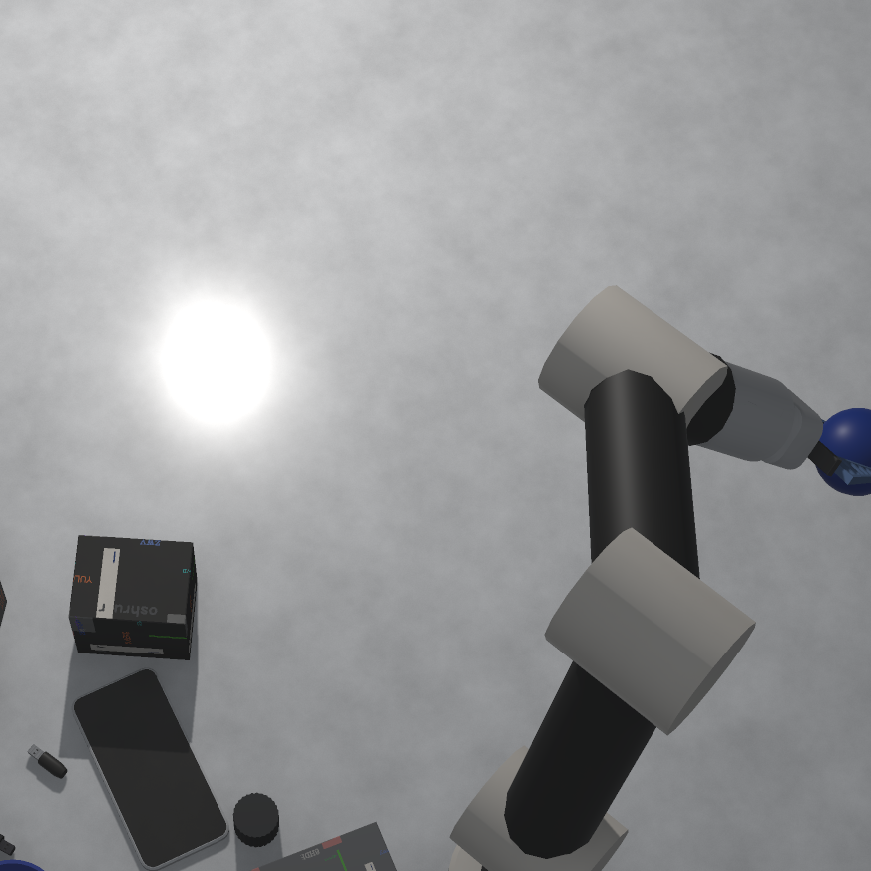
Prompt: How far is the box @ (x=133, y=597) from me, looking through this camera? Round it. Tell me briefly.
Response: 6 feet.

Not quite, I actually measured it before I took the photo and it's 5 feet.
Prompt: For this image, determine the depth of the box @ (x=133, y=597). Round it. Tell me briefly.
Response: From what you told me, 5 feet.

